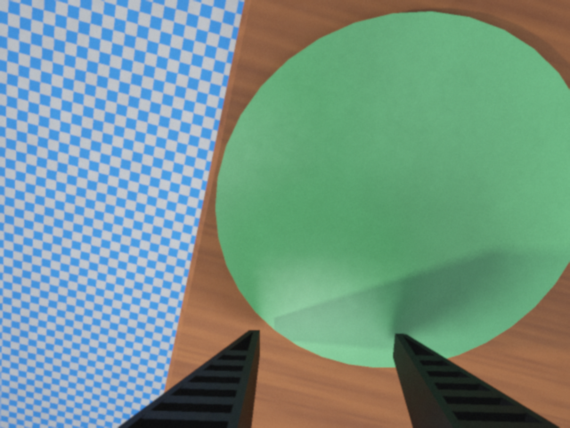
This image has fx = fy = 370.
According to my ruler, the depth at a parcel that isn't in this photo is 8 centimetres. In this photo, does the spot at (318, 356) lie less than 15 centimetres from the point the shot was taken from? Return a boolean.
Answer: True
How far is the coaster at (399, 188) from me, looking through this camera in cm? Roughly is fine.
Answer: 10 centimetres.
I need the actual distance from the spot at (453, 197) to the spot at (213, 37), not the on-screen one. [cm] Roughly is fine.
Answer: 75 centimetres.
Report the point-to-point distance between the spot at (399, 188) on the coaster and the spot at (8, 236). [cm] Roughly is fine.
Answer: 106 centimetres.
